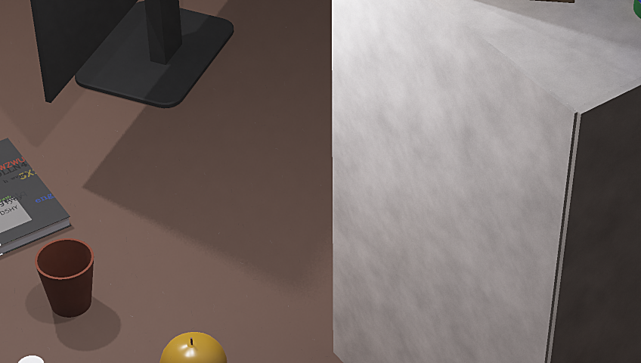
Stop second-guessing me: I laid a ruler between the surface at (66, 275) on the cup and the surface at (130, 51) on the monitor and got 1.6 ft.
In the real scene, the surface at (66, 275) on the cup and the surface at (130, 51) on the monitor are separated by 1.6 ft, point to point.
